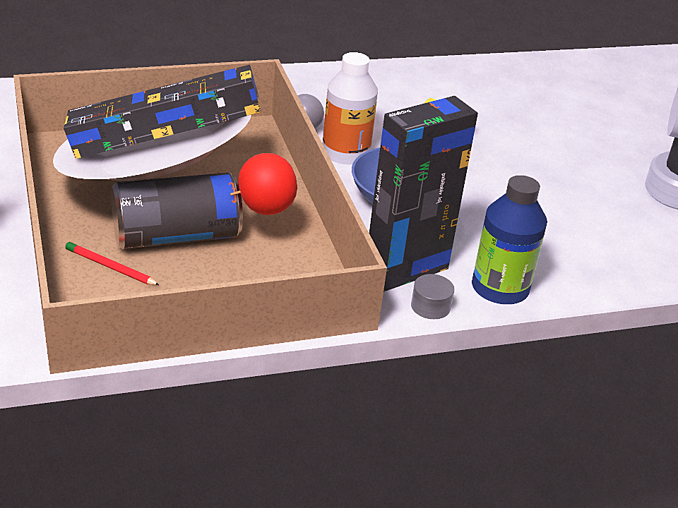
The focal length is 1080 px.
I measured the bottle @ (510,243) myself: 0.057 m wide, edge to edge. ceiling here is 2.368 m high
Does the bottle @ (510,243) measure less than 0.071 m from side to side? Yes.
